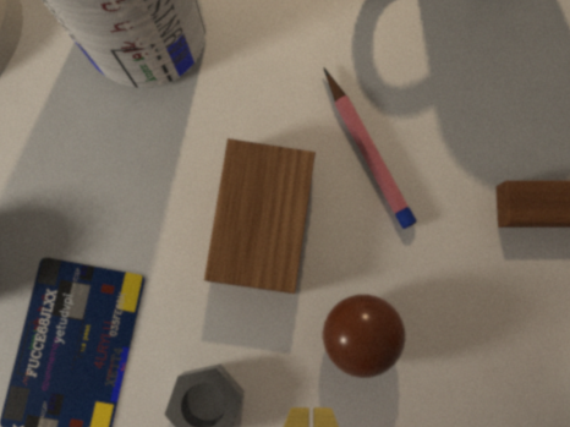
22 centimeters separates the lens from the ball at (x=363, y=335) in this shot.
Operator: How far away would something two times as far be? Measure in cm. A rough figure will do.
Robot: 44
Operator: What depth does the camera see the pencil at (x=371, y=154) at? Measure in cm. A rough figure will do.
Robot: 27
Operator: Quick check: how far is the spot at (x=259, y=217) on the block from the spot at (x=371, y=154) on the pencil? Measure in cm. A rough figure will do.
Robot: 7
